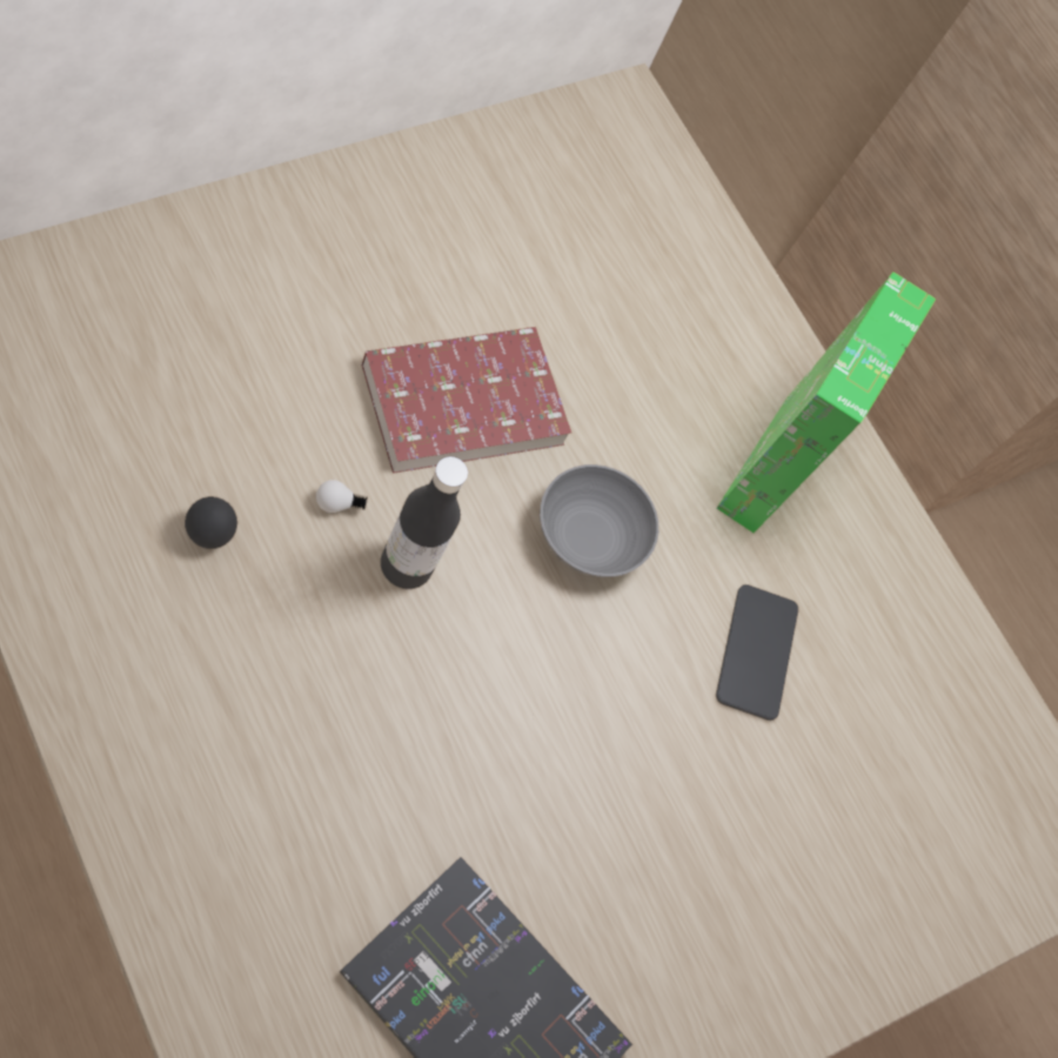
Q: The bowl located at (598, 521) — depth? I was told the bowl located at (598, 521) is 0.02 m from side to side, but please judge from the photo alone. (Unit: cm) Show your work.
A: True span ≈ 13.0 cm
Edges: (541, 520), (657, 520)
Span in the image = 657 - 541 = 116 px
Focal length ≈ 1530 px
Distance = focal length · true span / span in the image = 1530 · 13.0 / 116 = 171.5 cm
